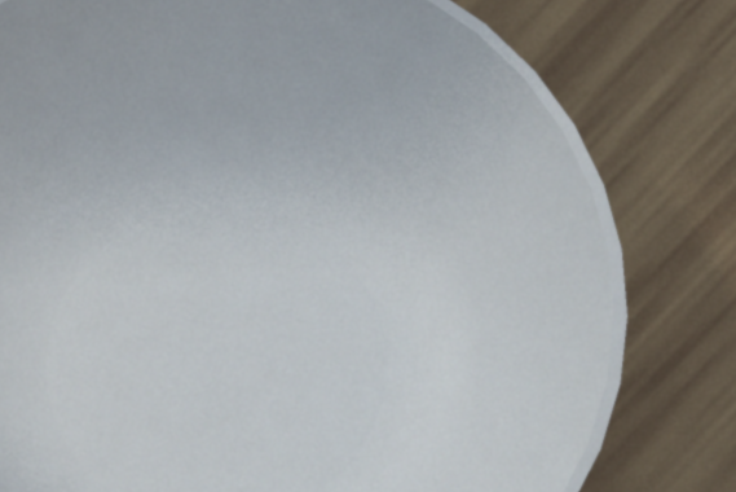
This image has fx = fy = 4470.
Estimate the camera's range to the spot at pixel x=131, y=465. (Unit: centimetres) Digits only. 102.7
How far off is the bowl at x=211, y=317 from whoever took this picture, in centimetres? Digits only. 104.1
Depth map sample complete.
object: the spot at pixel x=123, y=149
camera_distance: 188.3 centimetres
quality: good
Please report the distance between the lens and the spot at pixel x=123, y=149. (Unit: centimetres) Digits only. 188.3
